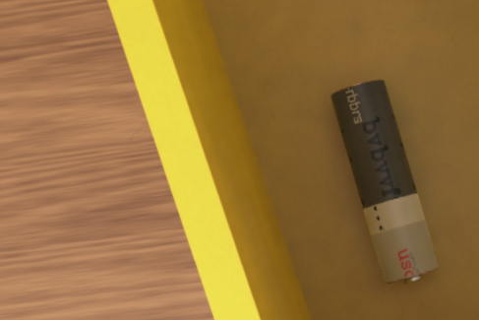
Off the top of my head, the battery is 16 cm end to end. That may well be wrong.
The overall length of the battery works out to 5.1 cm.
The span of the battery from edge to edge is 1.4 cm.
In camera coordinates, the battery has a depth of 43 cm.
